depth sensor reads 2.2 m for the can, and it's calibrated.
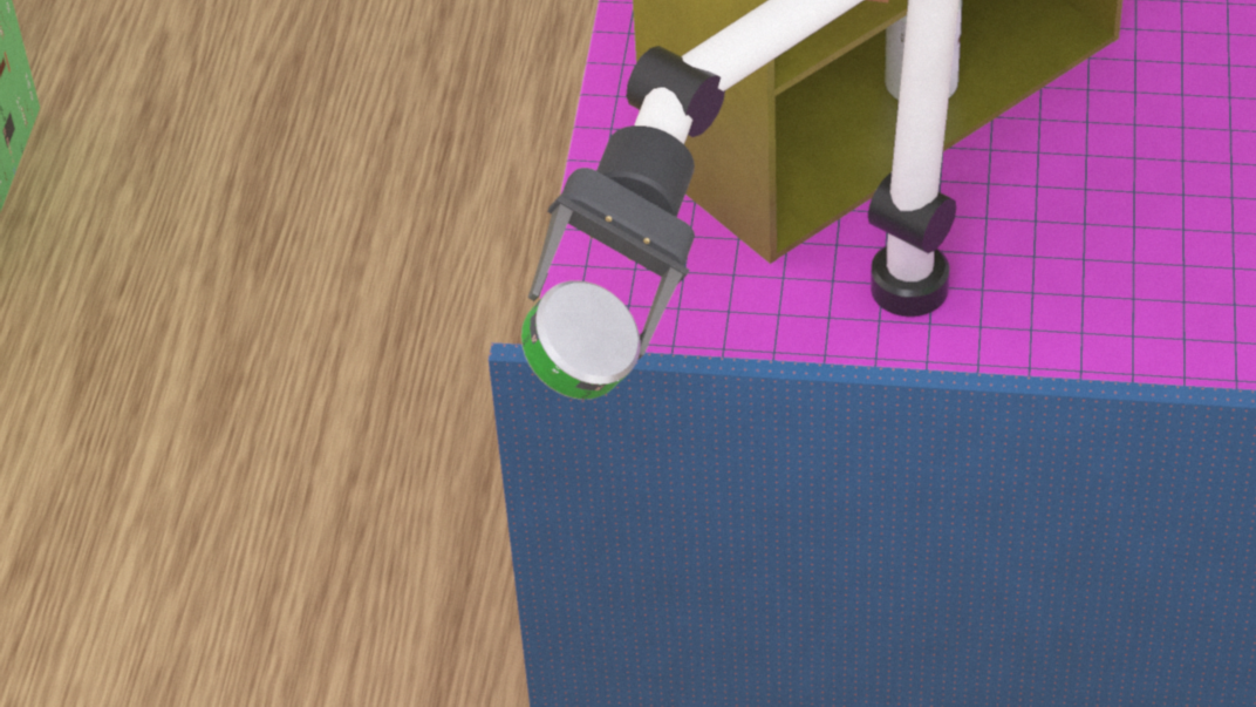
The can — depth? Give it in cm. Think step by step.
Depth ≈ 220.0 cm (your figure)
So the depth is 220.0 cm.
